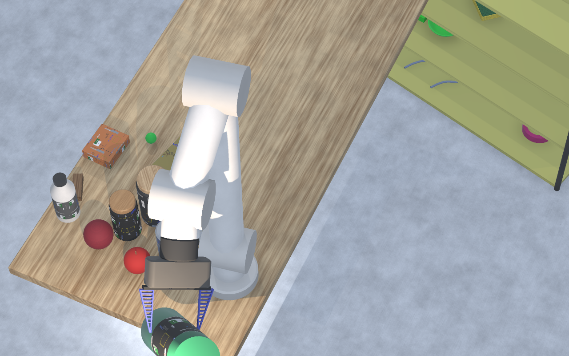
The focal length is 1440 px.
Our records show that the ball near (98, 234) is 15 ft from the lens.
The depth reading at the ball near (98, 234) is 15 ft.
